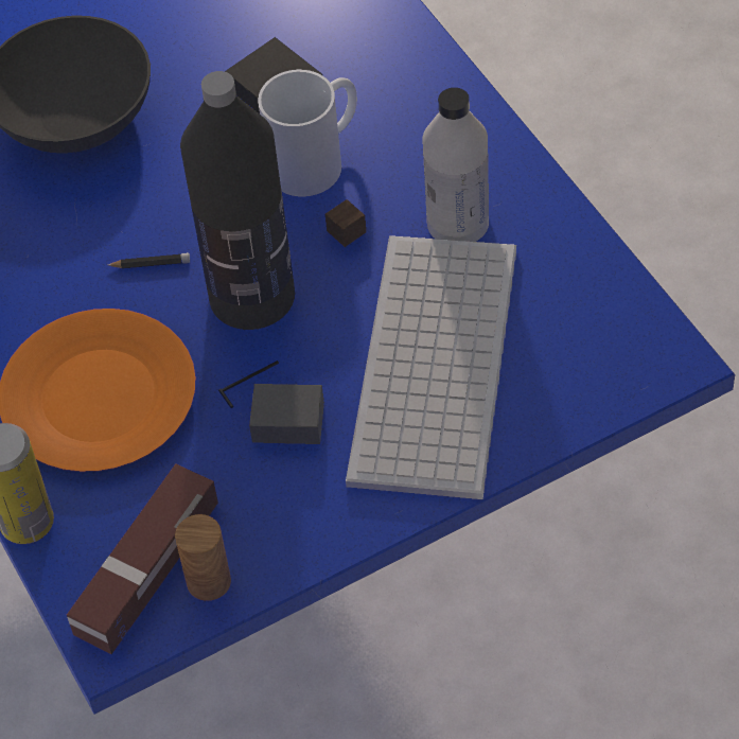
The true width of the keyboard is 0.13 m.
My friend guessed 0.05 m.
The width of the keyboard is 0.13 m.
